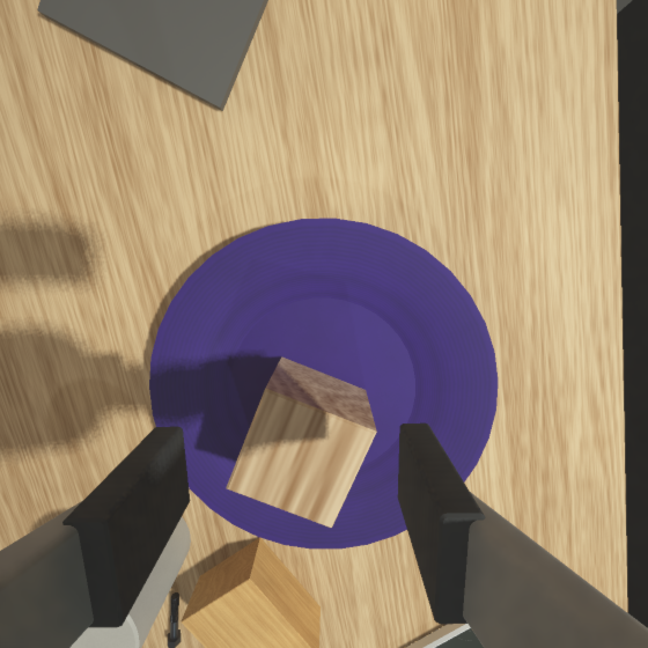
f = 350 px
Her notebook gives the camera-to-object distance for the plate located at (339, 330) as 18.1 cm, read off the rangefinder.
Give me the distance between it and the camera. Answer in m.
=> 0.181
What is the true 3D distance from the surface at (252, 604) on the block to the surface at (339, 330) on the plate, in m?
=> 0.151
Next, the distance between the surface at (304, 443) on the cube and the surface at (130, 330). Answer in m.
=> 0.116
